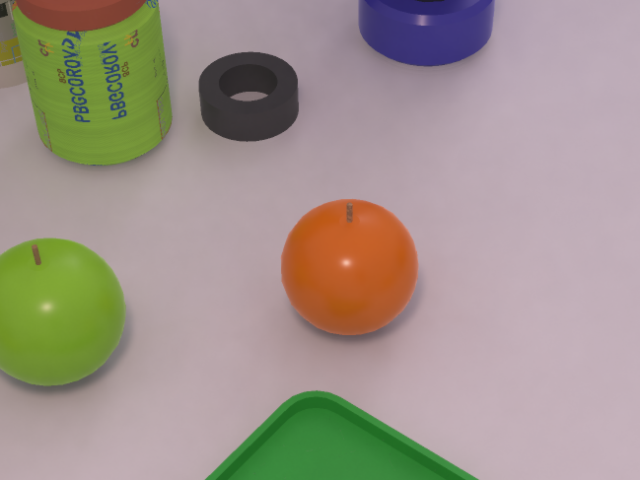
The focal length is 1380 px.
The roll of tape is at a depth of 29 in.
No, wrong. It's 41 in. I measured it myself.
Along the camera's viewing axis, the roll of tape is 41 in out.
